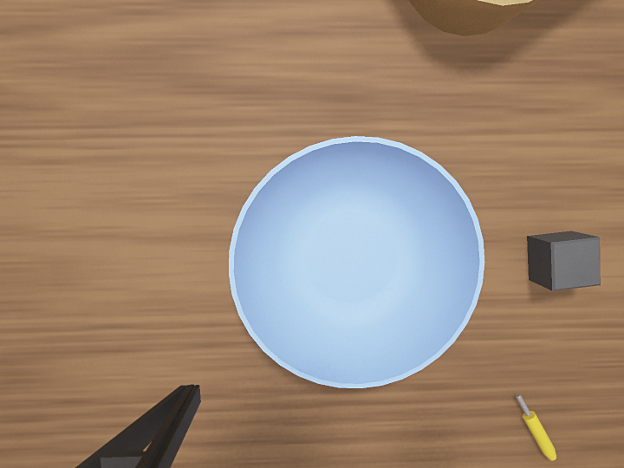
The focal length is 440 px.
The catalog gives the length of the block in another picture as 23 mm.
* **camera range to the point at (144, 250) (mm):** 300
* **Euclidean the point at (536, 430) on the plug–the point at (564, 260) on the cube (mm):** 131
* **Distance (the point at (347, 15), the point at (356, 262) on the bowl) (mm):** 161
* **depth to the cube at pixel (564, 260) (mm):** 279
